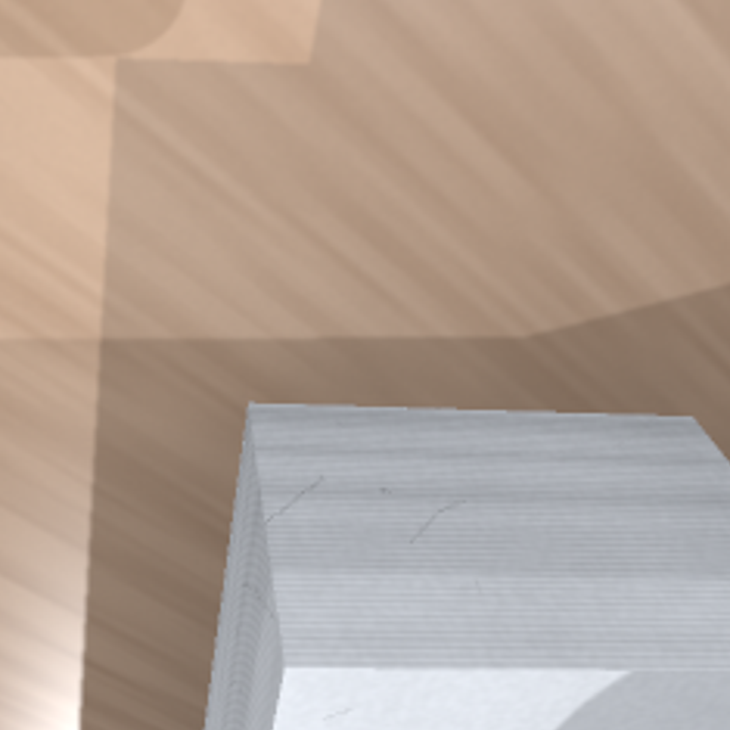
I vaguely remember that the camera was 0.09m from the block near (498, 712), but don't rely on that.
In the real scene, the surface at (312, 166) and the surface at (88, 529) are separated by 0.04m, point to point.
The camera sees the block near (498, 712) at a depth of 0.07m.
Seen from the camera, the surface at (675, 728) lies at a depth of 0.07m.
